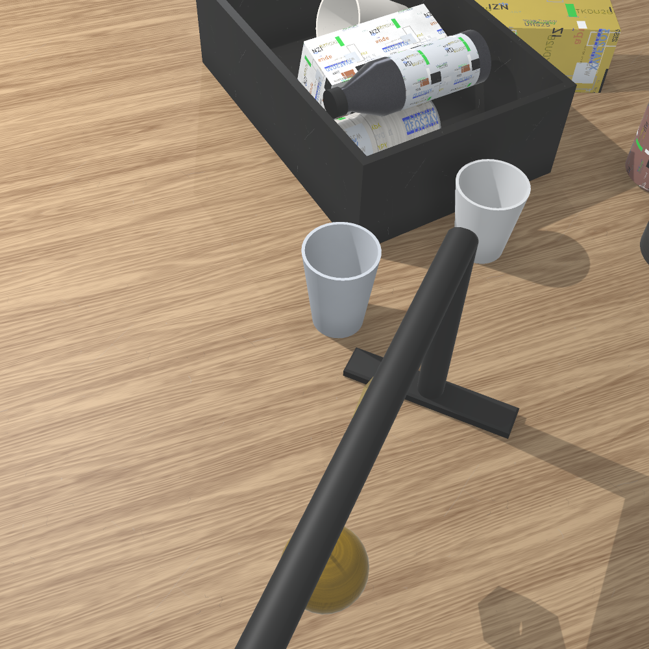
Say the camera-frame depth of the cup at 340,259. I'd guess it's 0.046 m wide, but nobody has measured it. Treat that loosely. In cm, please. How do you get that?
Real size ≈ 6.4 cm
Edge pixels: (304, 270), (372, 288)
Size in pixels = √((372 - 304)² + (288 - 270)²) = 70 px
Focal length ≈ 860 px
Depth = focal length × real size / size in pixels = 860 × 6.4 / 70 = 78.6 cm
